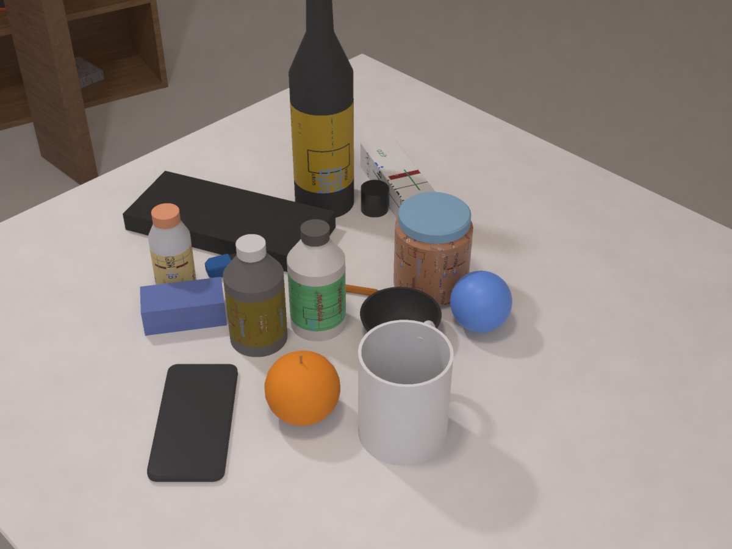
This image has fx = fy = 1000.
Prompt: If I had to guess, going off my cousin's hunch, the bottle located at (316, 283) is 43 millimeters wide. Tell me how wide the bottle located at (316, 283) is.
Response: 60 millimeters

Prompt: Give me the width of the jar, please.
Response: 83 millimeters

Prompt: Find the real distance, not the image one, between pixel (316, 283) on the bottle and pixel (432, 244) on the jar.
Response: 135 millimeters

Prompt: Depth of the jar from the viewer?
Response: 1075 millimeters

